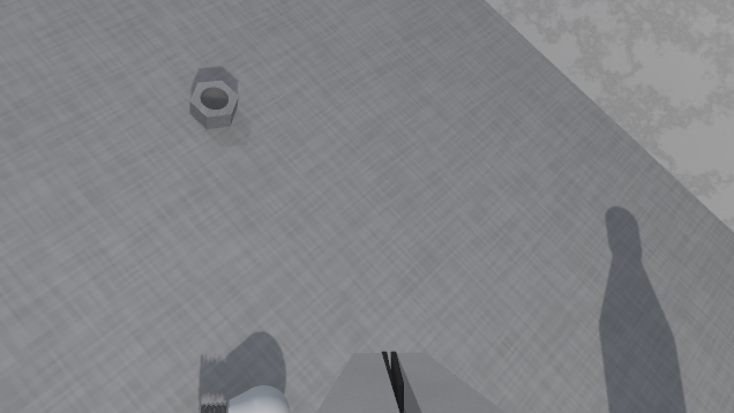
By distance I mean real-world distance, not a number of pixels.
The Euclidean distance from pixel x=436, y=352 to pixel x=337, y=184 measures 0.15 metres.
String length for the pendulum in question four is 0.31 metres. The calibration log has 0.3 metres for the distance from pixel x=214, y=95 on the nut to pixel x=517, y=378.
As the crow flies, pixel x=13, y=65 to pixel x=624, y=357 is 0.491 metres.
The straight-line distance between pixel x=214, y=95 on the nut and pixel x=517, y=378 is 0.3 metres.
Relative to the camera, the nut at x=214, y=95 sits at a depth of 0.404 metres.
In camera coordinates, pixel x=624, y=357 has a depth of 0.412 metres.
